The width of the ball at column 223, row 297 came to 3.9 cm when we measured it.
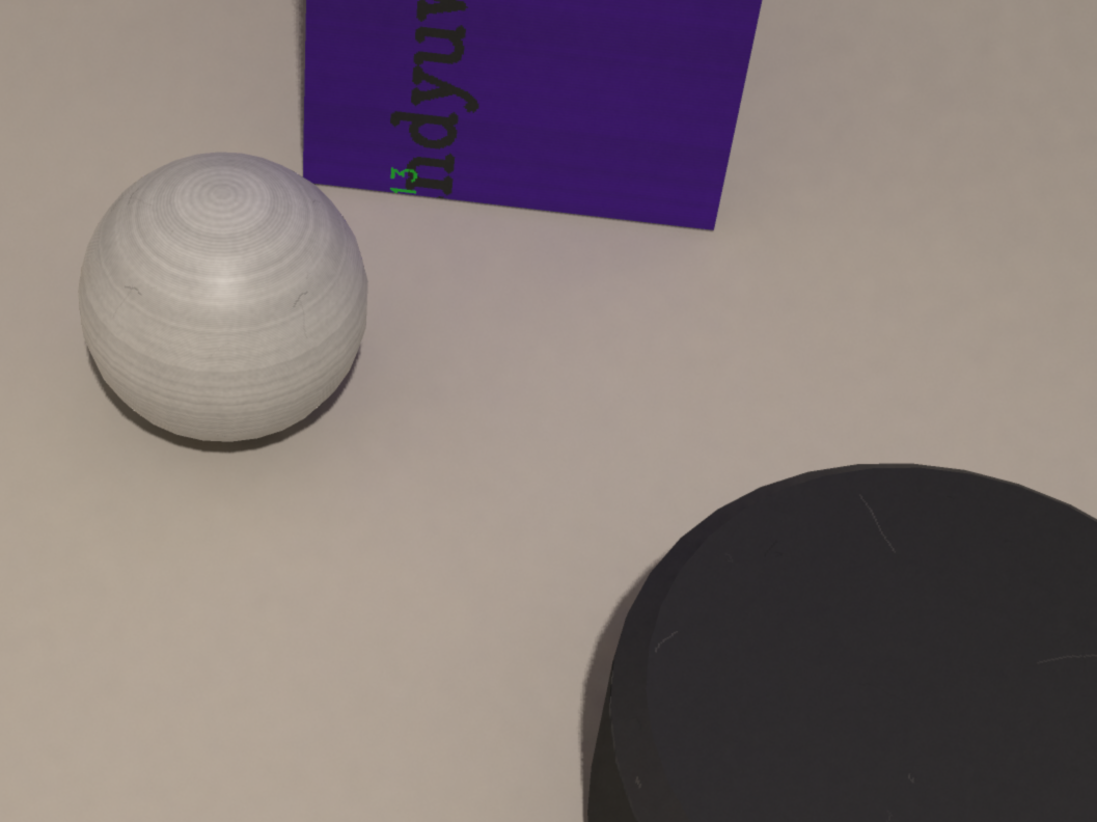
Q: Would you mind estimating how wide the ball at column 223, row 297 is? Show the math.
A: Real size = 3.9 cm, as given
No estimate is needed, so the answer is 3.9 cm.
